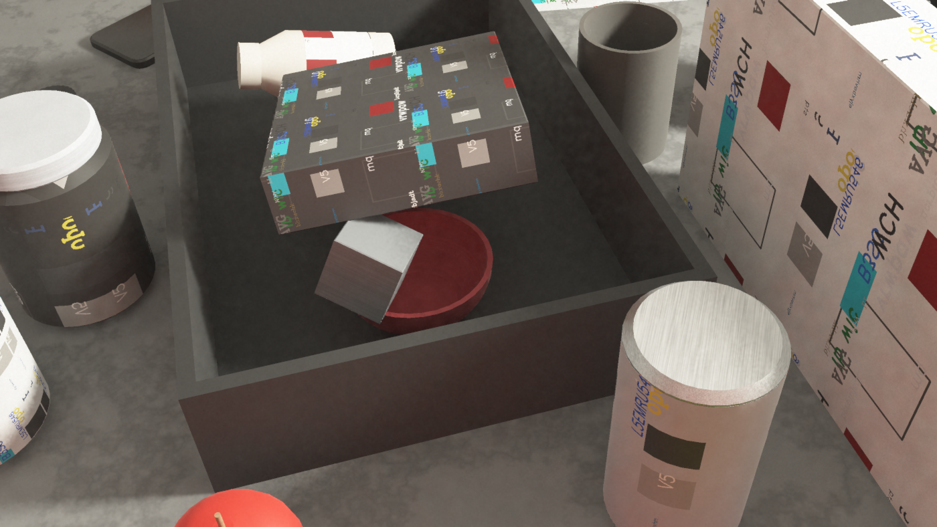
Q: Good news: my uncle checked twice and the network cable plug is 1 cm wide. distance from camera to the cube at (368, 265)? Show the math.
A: Actual size ≈ 3.9 cm
Opposite edges: (332, 246), (402, 279)
Size in the image = √((402 − 332)² + (279 − 246)²) = 77 px
Focal length ≈ 940 px
Distance from the camera = focal length × actual size / size in the image = 940 × 3.9 / 77 = 47.6 cm
